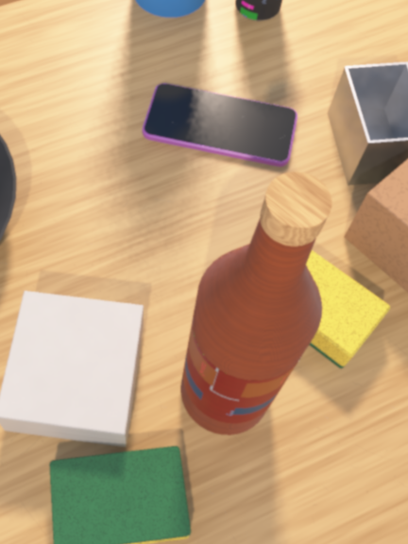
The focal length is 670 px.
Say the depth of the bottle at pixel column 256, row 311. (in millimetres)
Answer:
372 millimeters.
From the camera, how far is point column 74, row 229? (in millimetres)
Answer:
636 millimeters.
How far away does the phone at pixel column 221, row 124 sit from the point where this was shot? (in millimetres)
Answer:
696 millimeters.
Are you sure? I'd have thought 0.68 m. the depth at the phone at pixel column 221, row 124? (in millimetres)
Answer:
696 millimeters.
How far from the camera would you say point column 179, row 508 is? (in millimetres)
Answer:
511 millimeters.
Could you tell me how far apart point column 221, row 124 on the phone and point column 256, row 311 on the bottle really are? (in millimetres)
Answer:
367 millimeters.
